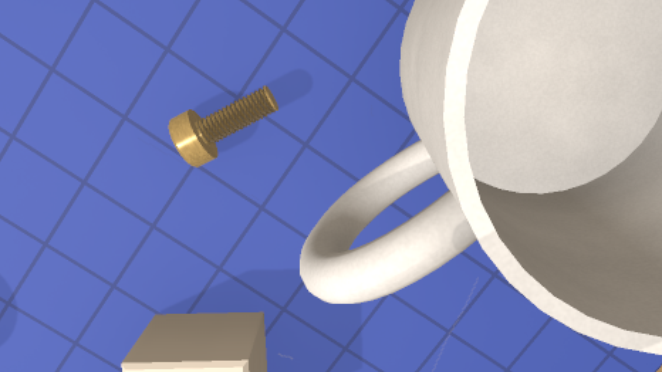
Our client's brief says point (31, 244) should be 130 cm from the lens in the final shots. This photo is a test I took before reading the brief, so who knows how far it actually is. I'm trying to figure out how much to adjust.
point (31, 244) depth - 21 cm.
